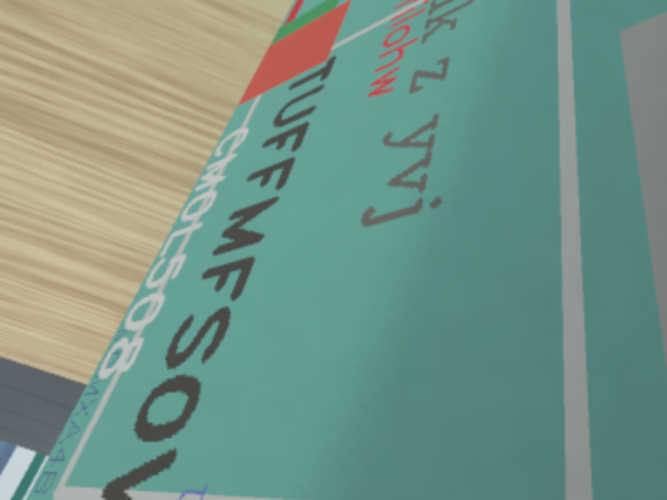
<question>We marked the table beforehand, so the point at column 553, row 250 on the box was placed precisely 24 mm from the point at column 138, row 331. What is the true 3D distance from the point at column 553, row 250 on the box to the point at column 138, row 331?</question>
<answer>24 mm</answer>
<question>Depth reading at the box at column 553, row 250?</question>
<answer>18 mm</answer>
